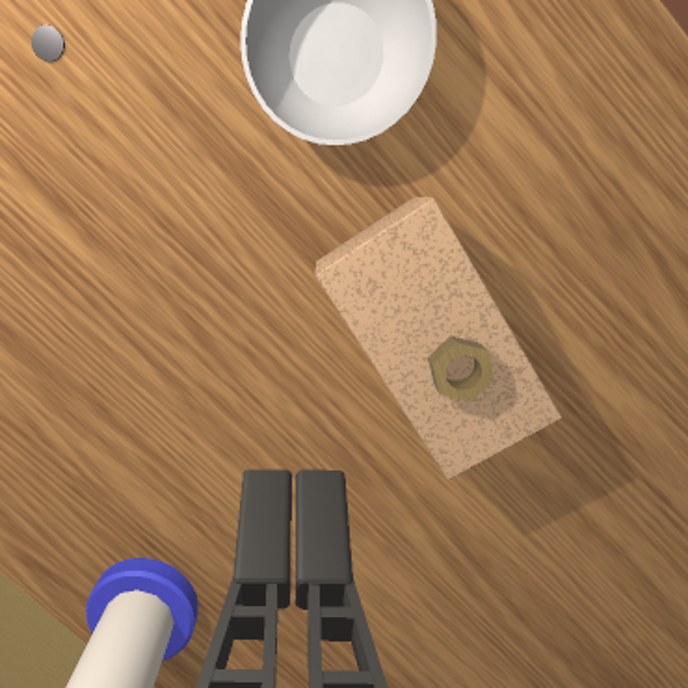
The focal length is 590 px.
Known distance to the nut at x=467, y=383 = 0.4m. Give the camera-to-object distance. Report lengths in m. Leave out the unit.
0.4
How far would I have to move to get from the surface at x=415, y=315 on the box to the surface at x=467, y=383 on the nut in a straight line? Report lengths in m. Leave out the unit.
0.057
